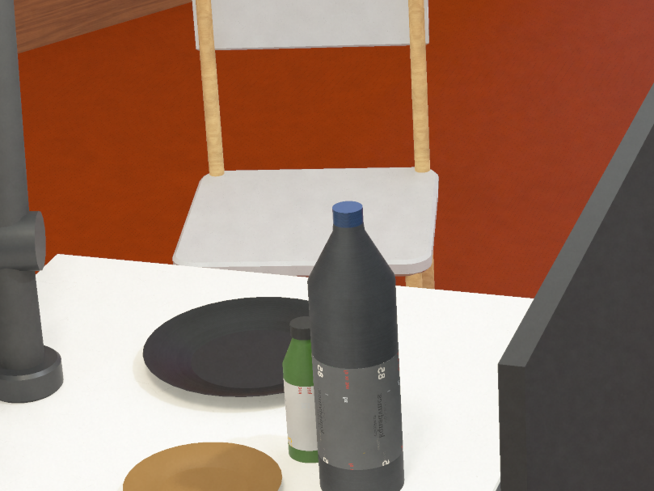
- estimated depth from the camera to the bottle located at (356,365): 2.15 metres
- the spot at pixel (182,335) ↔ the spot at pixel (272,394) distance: 0.21 metres
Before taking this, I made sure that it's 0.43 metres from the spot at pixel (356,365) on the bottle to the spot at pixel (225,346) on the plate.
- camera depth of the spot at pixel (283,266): 3.67 metres
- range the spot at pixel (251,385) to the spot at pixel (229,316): 0.17 metres
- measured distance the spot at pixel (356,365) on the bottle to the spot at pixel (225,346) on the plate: 0.43 metres
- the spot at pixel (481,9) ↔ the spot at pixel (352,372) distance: 4.27 metres
